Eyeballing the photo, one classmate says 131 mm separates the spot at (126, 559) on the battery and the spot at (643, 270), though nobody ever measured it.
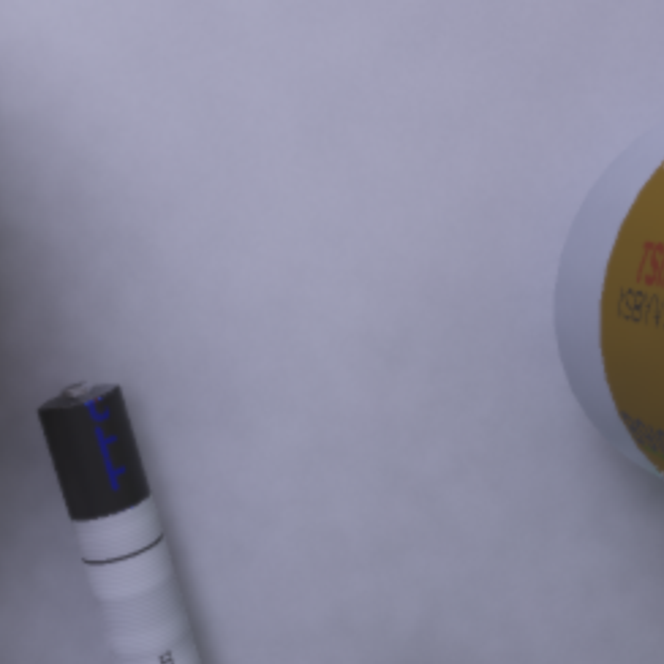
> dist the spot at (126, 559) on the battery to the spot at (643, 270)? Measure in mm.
Around 68 mm, point to point.
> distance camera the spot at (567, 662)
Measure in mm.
150 mm or so.
